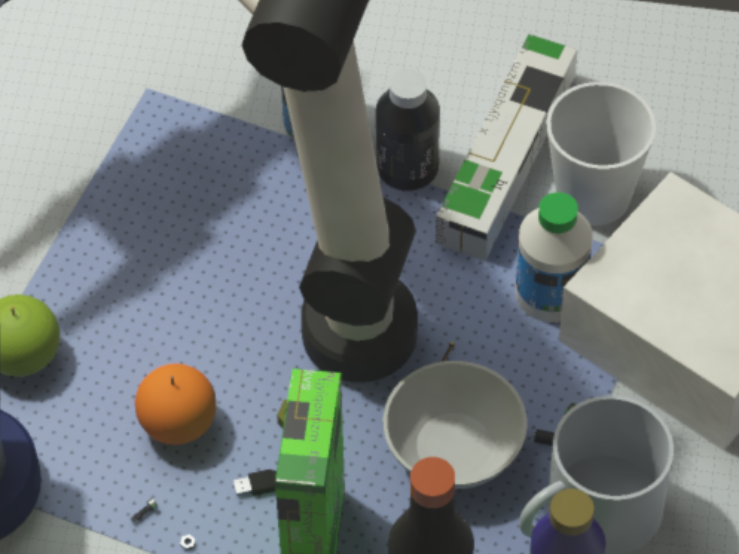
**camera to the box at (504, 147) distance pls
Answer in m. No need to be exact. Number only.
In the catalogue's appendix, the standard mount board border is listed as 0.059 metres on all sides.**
2.1

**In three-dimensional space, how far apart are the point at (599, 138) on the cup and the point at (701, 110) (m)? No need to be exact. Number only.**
0.1

